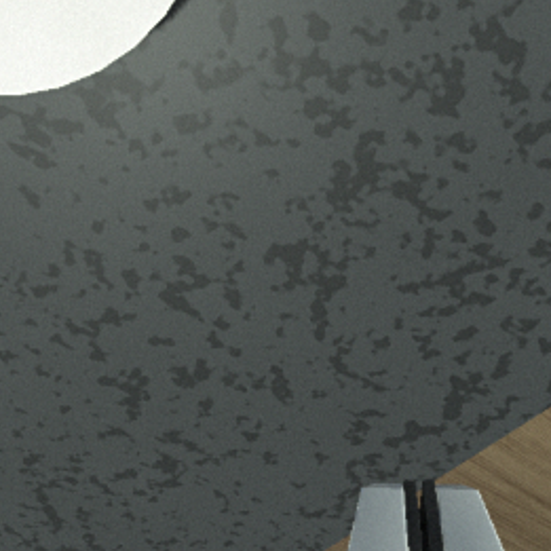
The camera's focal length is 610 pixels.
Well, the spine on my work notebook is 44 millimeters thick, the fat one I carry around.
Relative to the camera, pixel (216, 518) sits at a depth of 321 millimeters.
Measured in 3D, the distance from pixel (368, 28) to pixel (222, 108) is 50 millimeters.
